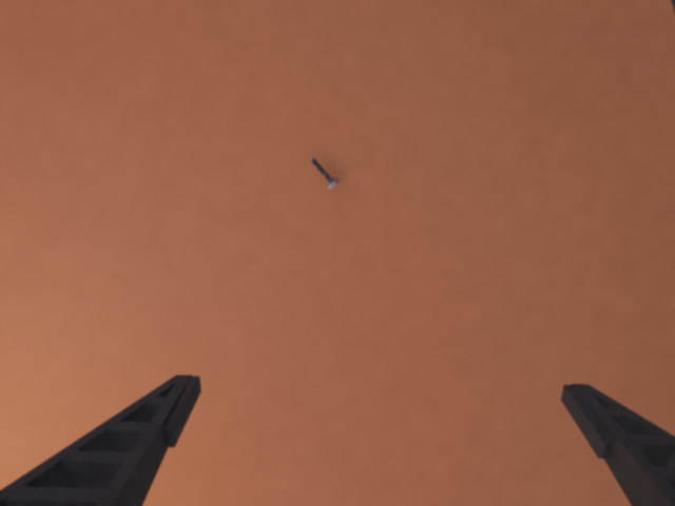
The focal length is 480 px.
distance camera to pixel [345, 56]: 30.4 cm
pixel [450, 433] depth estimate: 42 cm
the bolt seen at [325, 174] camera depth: 32.6 cm
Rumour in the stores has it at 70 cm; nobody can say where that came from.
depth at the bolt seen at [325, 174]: 32.6 cm
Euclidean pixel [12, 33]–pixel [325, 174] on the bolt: 21.4 cm
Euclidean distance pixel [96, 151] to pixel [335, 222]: 17.2 cm
